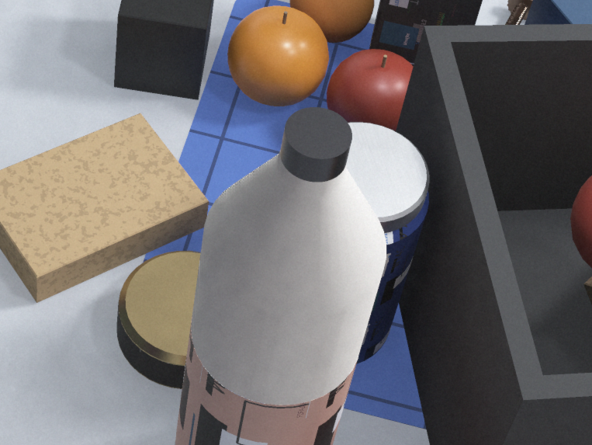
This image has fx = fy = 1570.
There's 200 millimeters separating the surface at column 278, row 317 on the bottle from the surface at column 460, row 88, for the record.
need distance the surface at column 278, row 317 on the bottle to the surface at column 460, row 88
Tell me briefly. 200 millimeters
